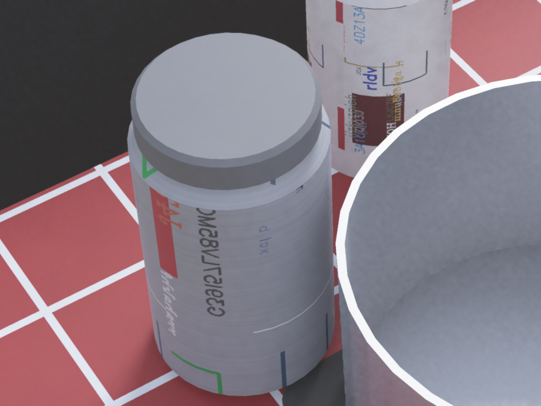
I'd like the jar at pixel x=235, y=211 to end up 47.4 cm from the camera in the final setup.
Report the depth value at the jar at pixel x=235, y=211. Approx. 60.2 cm
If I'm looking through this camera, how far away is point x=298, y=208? Approx. 61.4 cm
